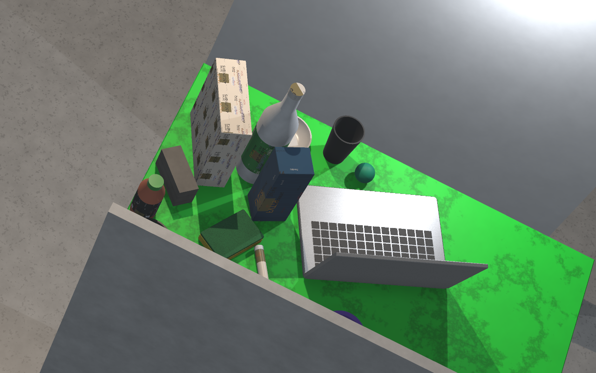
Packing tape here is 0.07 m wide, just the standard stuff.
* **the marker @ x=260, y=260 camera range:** 3.07 m
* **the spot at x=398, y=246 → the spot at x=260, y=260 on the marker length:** 0.31 m
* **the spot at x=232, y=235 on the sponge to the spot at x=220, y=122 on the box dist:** 0.24 m
